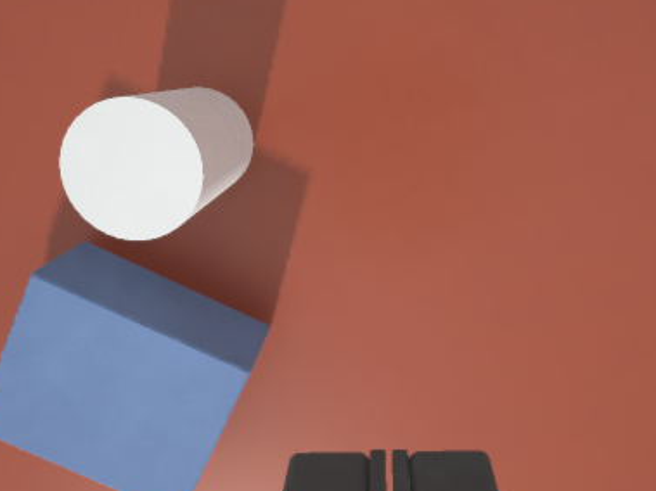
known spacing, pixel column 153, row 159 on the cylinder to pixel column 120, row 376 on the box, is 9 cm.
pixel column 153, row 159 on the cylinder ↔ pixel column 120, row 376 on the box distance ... 9 cm
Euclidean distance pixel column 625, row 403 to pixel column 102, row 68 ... 24 cm
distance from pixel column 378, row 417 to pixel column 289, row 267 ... 7 cm
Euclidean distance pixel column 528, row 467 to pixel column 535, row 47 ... 17 cm
